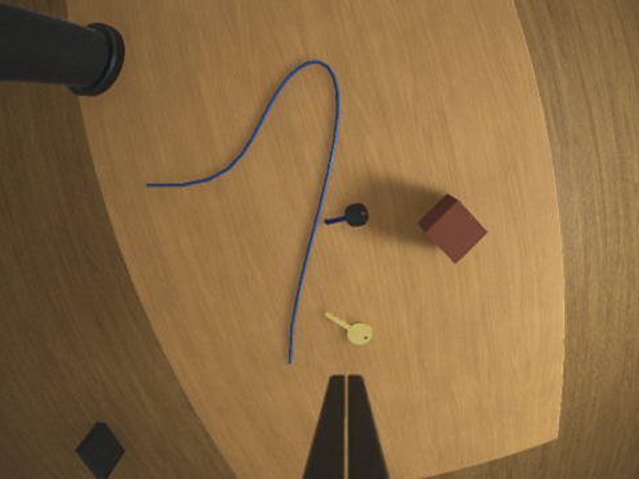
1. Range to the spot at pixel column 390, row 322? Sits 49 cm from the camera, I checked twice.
49 cm
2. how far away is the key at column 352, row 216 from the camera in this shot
45.3 cm
